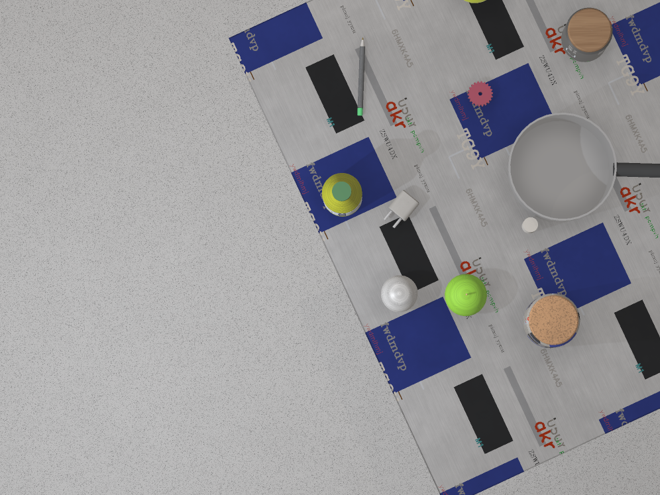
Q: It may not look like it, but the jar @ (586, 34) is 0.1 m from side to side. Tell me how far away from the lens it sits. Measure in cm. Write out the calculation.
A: True size = 10.0 cm (given)
Edges: (566, 24), (608, 45)
Size in pixels = √((608 − 566)² + (45 − 24)²) = 47 px
Focal length ≈ 3240 px
Depth = focal length × true size / size in pixels = 3240 × 10.0 / 47 = 689.4 cm
